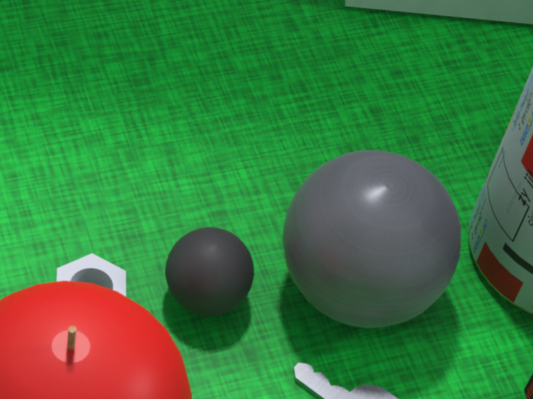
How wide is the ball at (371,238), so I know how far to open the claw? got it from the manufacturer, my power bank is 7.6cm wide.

The ball at (371,238): about 6.5cm.

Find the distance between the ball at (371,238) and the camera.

56.1cm, roughly.

